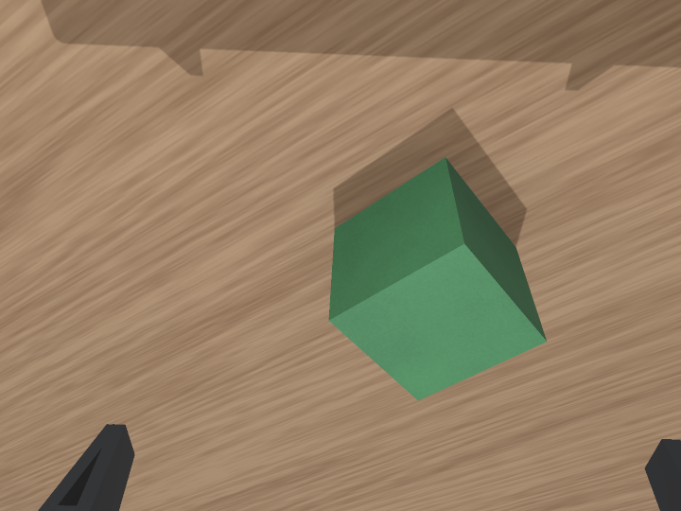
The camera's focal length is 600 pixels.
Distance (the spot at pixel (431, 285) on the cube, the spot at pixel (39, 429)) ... 0.196 metres.
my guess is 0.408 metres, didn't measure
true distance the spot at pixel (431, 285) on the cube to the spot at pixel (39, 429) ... 0.196 metres.
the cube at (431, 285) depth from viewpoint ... 0.145 metres.
